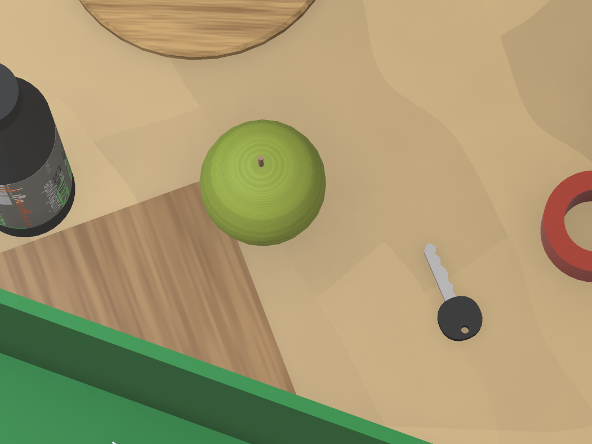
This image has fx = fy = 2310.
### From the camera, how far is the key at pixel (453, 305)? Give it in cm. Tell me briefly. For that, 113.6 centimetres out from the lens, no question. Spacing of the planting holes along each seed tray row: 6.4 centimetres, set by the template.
That's 113.6 centimeters.

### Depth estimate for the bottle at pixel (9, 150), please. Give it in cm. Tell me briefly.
It's 104.8 centimeters away.

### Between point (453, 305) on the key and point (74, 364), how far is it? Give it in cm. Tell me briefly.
It comes to 18.9 centimeters.

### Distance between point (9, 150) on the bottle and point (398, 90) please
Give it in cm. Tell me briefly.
Straight line: 22.4 centimeters.

